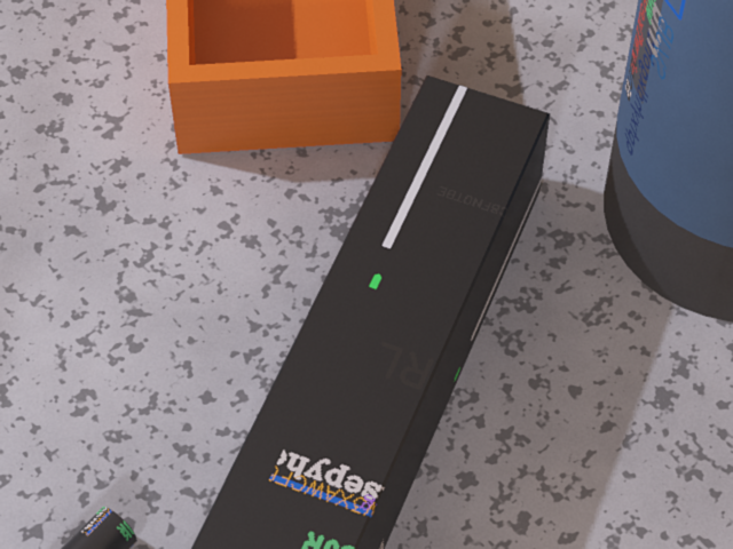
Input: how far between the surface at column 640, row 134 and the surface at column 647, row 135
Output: 0.5 centimetres
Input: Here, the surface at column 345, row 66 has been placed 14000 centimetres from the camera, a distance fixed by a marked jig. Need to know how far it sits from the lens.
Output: I think there's been a mix-up: it looks like 59.6 centimetres, not 14000 centimetres.
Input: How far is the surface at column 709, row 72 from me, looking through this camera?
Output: 50.3 centimetres
